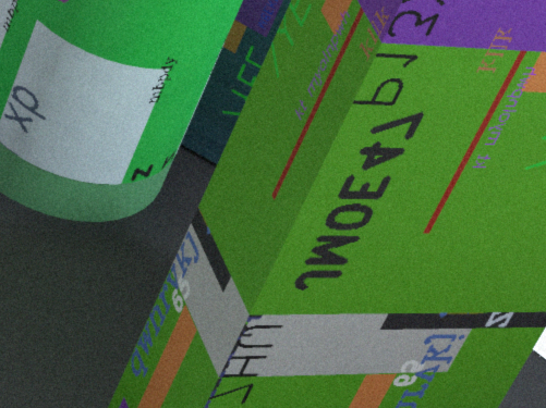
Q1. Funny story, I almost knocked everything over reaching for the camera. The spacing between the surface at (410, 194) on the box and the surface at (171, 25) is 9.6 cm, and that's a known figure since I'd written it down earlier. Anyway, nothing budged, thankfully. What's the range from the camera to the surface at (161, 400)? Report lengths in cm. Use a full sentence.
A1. The surface at (161, 400) sits 46.7 cm from the camera.

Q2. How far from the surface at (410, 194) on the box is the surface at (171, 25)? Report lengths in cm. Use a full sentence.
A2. The direct distance between the surface at (410, 194) on the box and the surface at (171, 25) works out to 9.6 cm.

